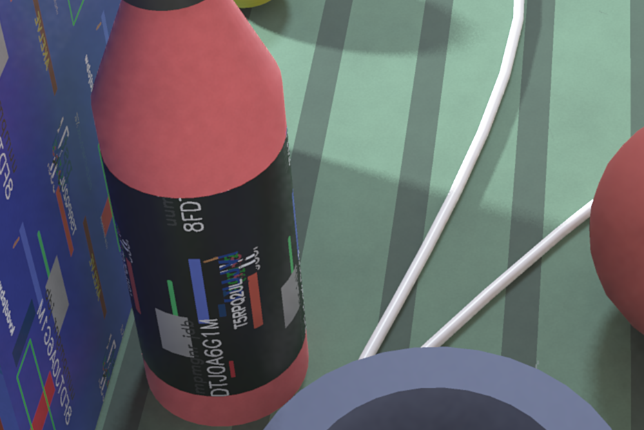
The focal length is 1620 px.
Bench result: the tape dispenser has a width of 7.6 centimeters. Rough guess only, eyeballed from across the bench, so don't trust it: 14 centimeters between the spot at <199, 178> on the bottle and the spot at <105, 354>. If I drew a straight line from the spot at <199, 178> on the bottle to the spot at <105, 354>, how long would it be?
Around 11 centimeters.

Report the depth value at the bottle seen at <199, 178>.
About 44 centimeters from the camera.

